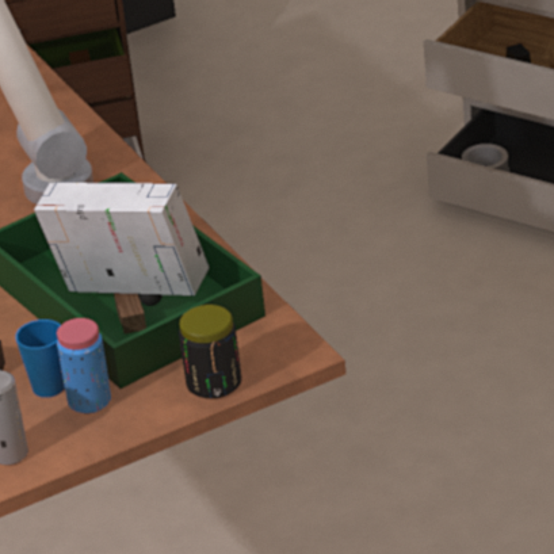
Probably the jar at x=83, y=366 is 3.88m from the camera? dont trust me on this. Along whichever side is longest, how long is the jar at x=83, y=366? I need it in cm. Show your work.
Distance from the camera ≈ 367.6 cm
Edges: (75, 318), (91, 412)
Size in pixels = √((91 − 75)² + (412 − 318)²) = 95 px
Focal length ≈ 2580 px
Actual size = distance from the camera × size in pixels / focal length = 367.6 × 95 / 2580 = 13.5 cm
